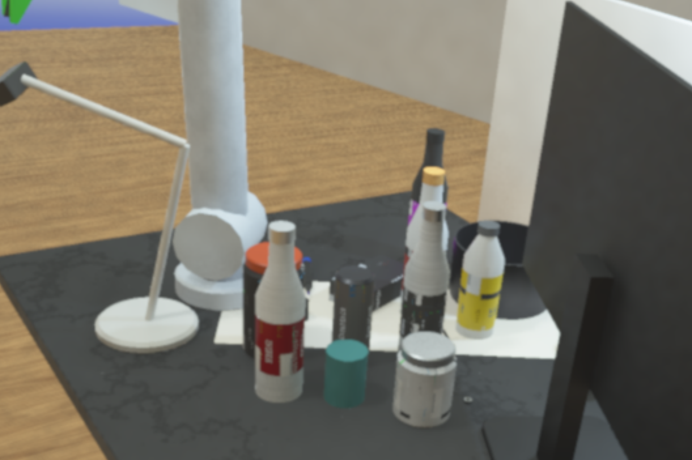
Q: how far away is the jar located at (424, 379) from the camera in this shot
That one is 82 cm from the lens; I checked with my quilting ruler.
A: 82 cm
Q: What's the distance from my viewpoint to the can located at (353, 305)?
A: 88.9 cm
